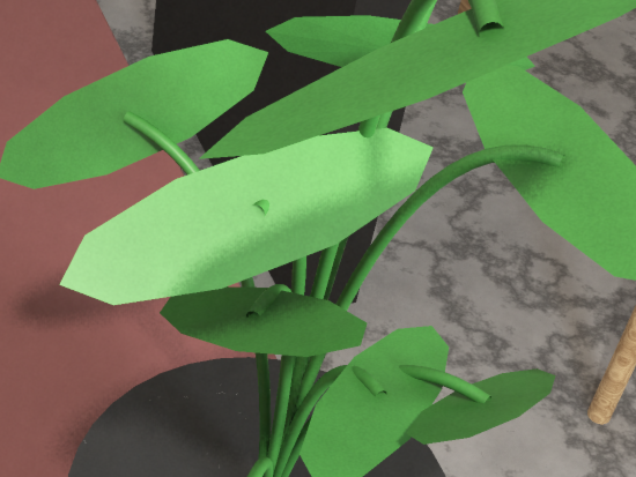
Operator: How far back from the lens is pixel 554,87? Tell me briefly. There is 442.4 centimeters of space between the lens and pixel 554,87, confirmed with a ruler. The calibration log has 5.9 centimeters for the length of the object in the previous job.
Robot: 442.4 centimeters.
